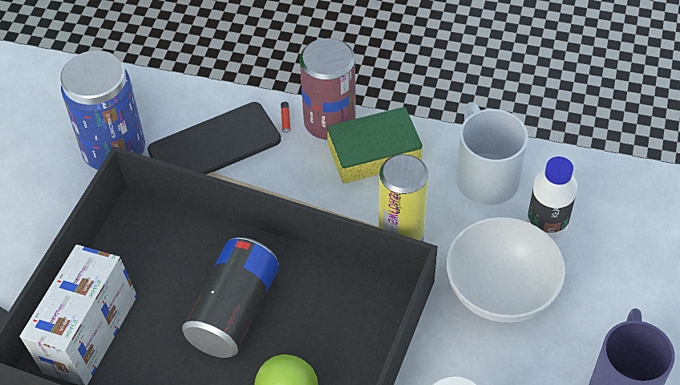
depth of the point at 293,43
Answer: 242cm.
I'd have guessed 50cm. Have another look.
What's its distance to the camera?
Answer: 242cm.
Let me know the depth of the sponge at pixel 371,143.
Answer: 140cm.
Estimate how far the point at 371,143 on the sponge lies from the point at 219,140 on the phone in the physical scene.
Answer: 19cm.
